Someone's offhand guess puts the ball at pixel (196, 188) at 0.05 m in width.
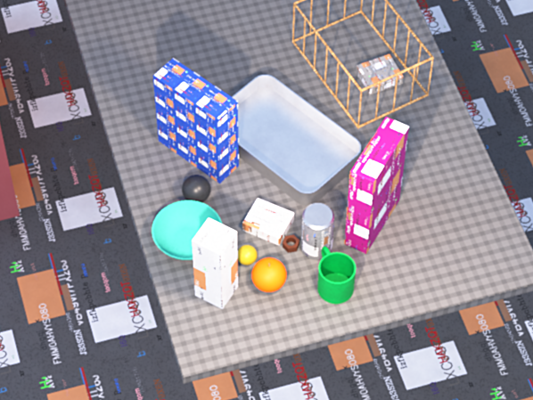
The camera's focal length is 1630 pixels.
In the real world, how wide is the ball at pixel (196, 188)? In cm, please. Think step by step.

Depth ≈ 347.3 cm
Opposite edges: (182, 185), (210, 190)
Apparent span = sqrt((210 - 182)^2 + (190 - 185)^2) = 28 px
Real span = depth * apparent span / focal length = 347.3 * 28 / 1630 = 6.0 cm
